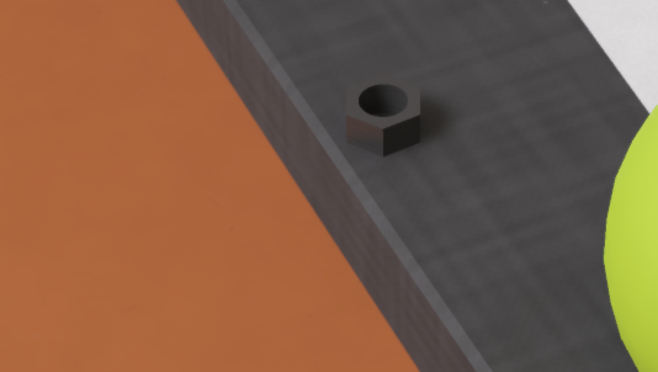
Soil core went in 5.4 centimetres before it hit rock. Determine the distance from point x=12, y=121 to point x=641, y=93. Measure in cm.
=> 134.5 centimetres
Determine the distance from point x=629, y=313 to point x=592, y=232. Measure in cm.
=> 7.1 centimetres
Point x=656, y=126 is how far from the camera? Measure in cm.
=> 38 centimetres
